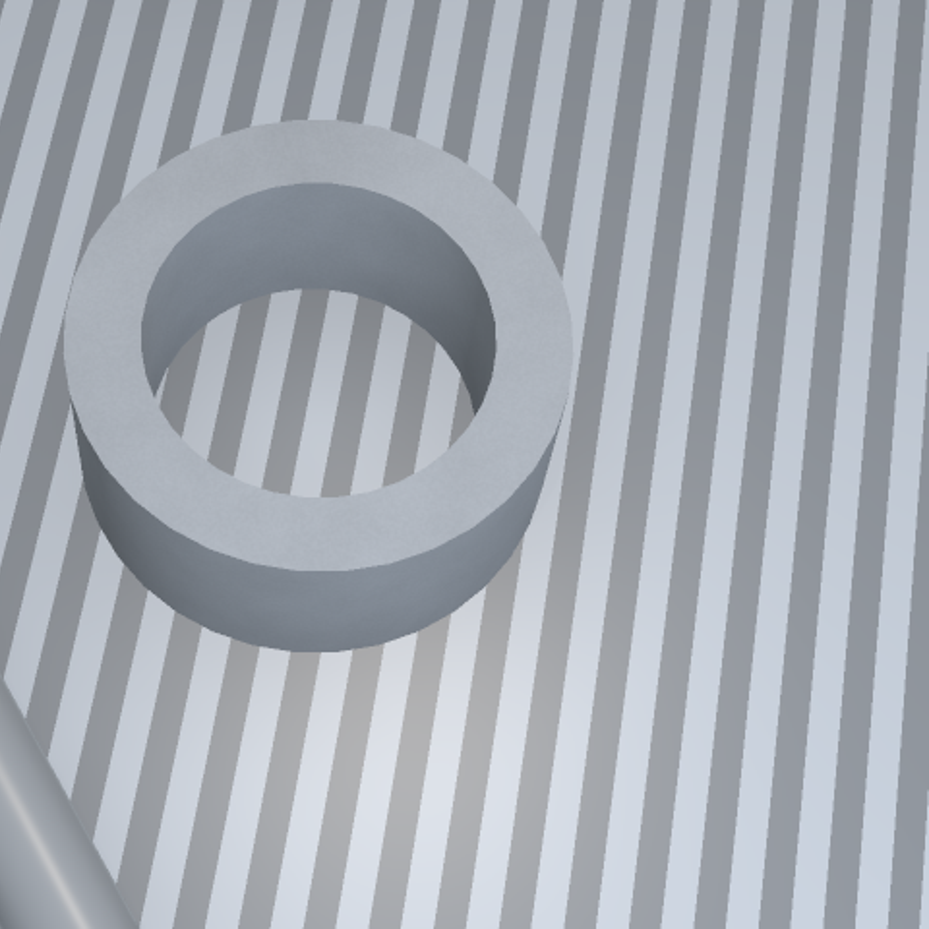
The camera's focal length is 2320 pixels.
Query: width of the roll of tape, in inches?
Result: 4.2 inches
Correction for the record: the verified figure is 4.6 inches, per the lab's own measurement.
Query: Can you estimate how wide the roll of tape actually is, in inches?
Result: 4.6 inches
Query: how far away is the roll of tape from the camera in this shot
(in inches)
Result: 23.2 inches
